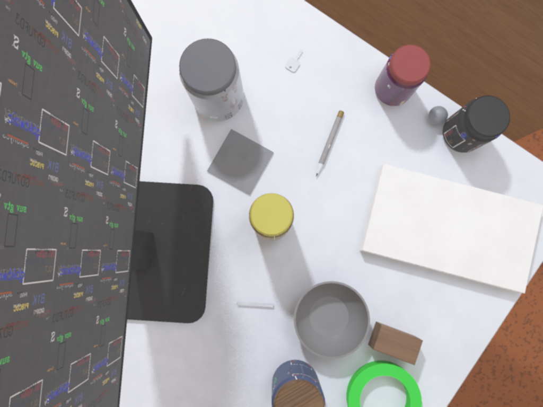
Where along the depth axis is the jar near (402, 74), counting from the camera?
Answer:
27.8 in
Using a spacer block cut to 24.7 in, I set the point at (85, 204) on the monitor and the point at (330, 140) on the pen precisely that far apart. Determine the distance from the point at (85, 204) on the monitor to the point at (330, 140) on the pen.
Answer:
24.7 in
